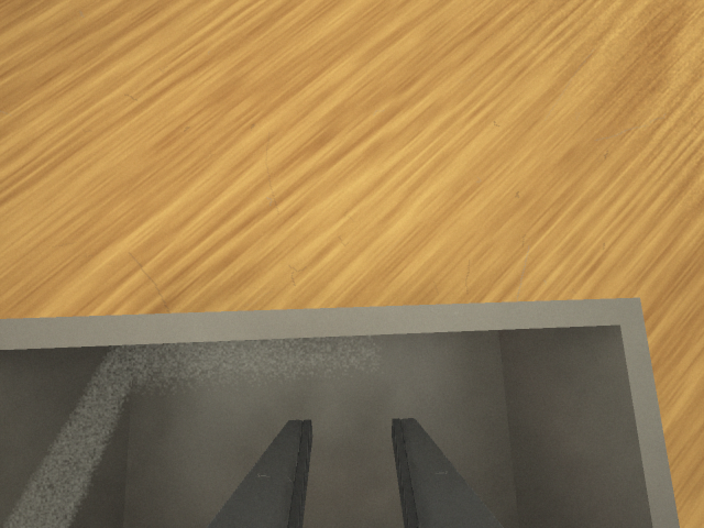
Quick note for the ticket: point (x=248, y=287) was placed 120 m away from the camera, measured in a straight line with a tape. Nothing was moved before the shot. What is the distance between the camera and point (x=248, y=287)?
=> That 120 m doesn't fit this picture. I'd estimate 123 mm.
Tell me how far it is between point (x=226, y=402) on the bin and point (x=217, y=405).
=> Around 3 mm.
